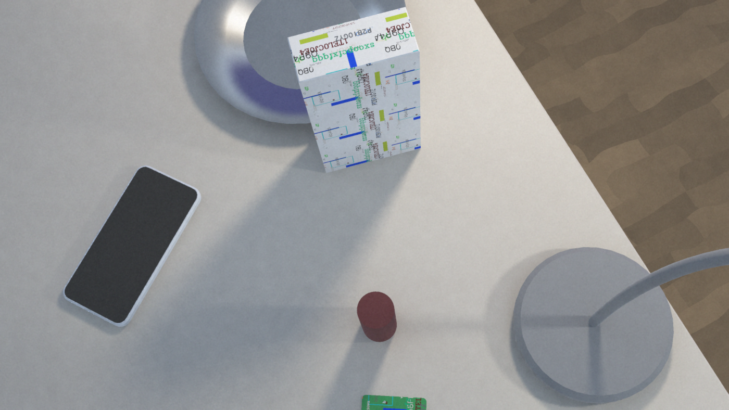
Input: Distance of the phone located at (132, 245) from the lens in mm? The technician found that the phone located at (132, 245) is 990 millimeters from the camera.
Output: 990 millimeters
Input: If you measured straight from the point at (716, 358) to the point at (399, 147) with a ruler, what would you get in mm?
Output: Around 1225 millimeters
